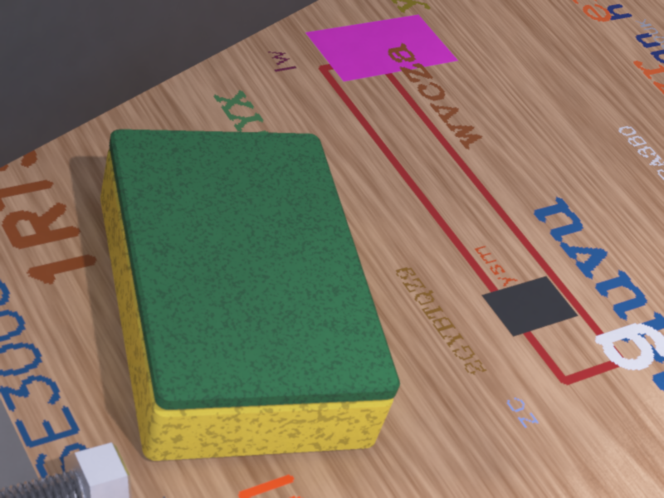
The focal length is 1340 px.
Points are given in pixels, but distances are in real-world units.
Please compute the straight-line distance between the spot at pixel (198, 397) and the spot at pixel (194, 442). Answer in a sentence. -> I'd say 0.02 m.
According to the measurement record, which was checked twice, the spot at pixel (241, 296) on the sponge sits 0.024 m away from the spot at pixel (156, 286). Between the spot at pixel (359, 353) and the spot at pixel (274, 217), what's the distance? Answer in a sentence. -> I get 0.054 m.
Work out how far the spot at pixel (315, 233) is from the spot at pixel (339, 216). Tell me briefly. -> 0.012 m
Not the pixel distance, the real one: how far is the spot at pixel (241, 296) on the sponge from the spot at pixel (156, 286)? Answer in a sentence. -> It comes to 0.024 m.
